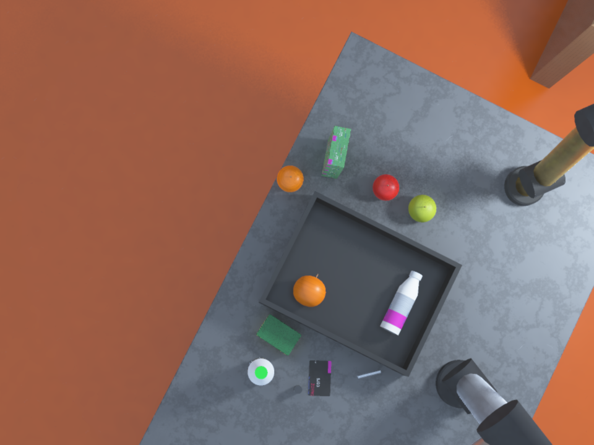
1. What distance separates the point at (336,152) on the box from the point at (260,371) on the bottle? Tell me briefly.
Looks like 1.8 ft.
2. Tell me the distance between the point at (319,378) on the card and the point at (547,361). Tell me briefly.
approx 1.9 ft
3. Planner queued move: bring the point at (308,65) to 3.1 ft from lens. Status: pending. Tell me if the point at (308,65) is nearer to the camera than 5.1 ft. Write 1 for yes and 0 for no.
0
